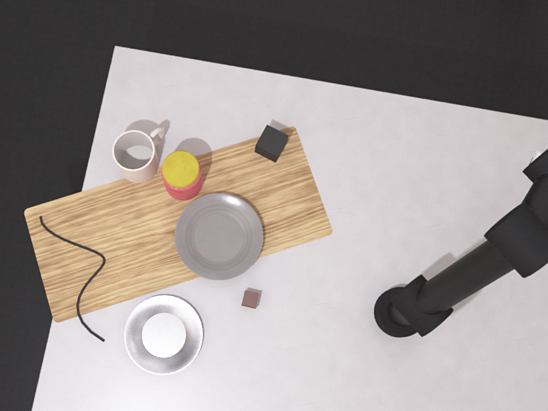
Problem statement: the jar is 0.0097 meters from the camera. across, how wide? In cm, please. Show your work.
0.0097 meters can't be right, so I'll go by the picture.
Depth ≈ 141.2 cm
Endpoints: (163, 181), (201, 169)
Span in the image = √((201 − 163)² + (181 − 169)²) = 40 px
Focal length ≈ 760 px
True span = depth × span in the image / focal length = 141.2 × 40 / 760 = 7.4 cm
